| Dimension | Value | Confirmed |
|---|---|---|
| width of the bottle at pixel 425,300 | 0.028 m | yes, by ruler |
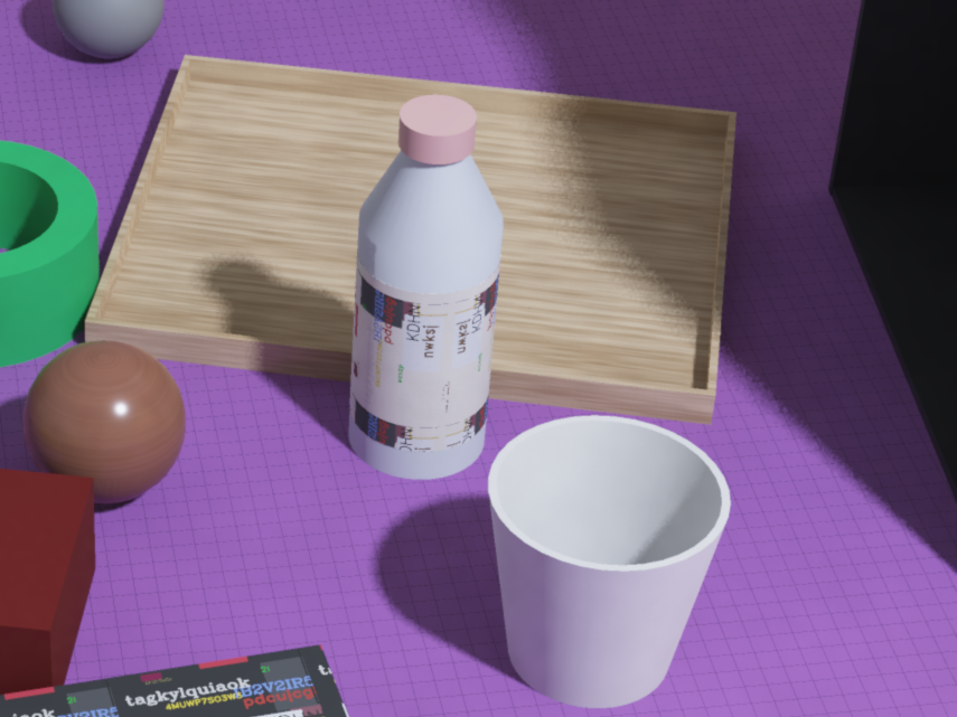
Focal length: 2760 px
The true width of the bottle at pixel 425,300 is 0.028 m.
